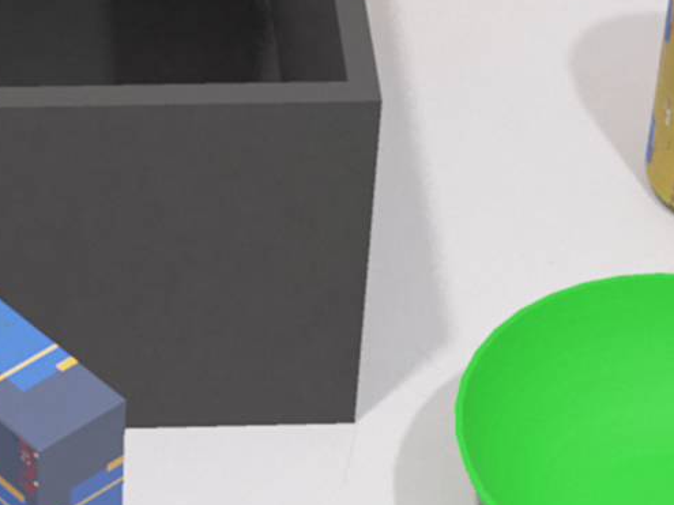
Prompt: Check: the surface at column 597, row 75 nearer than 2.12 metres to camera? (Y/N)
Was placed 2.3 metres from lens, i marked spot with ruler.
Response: N

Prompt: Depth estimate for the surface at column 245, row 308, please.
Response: Around 1.98 metres

